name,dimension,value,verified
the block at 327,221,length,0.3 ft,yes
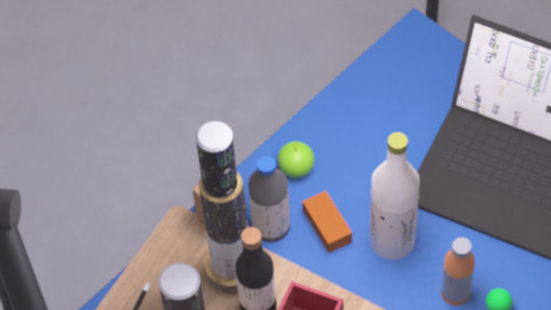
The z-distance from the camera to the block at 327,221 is 7.8 ft.
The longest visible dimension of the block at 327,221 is 0.3 ft.
